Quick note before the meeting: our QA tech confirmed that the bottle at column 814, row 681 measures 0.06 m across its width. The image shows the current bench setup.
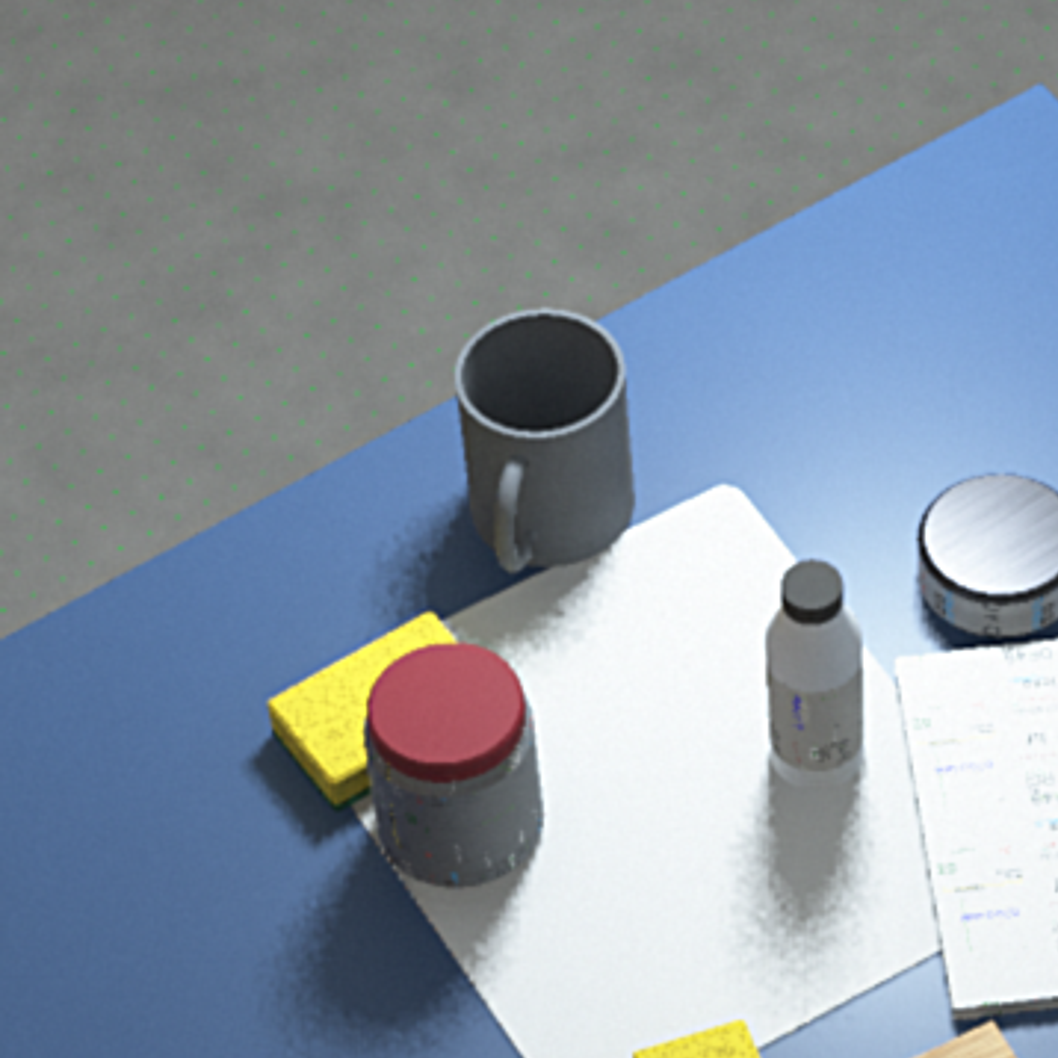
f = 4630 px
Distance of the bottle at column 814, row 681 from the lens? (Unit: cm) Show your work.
Actual size = 6.0 cm (your figure)
Endpoints: (766, 673), (861, 673)
Size in pixels = 861 - 766 = 95 px
Depth = focal length * actual size / size in pixels = 4630 * 6.0 / 95 = 292.4 cm
